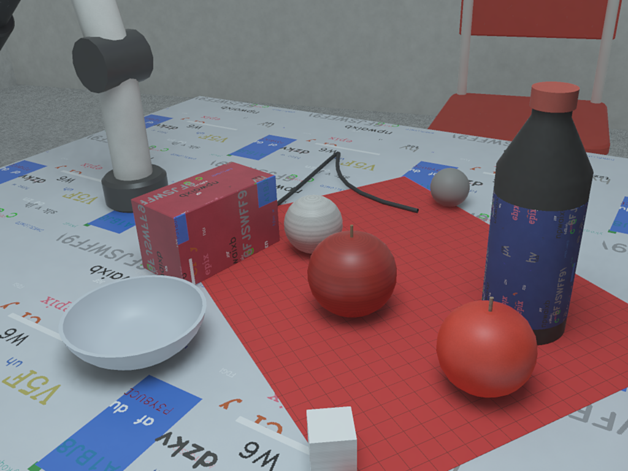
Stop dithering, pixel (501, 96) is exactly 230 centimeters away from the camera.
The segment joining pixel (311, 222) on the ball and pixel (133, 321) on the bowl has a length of 22 centimeters.
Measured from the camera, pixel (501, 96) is 230 centimeters away.
